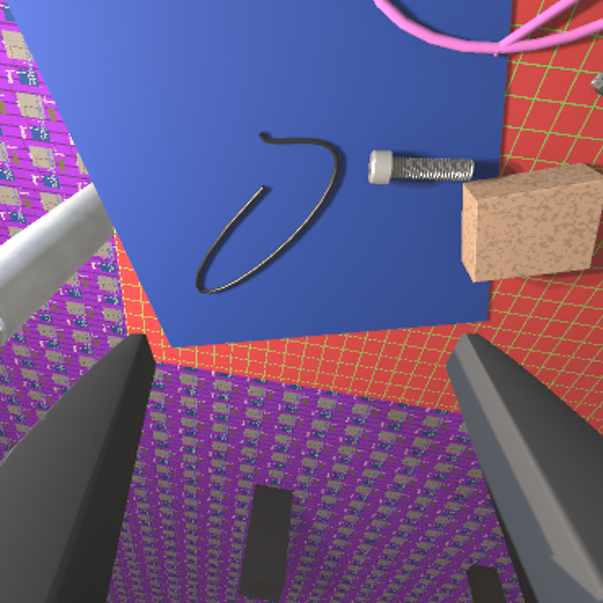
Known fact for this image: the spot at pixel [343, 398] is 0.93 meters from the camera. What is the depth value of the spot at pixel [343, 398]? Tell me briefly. You said it's 0.93 meters.
